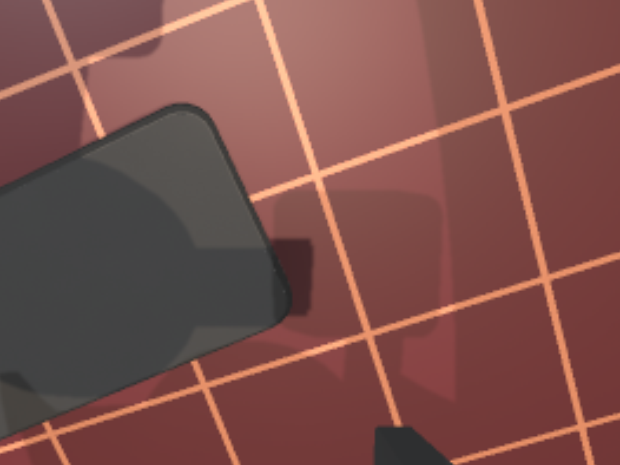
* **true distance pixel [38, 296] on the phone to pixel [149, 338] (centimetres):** 3.5
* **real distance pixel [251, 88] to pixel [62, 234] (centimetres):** 6.8
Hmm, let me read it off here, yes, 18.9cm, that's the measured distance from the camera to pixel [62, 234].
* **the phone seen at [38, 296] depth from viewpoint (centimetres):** 19.4
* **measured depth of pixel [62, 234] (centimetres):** 18.9
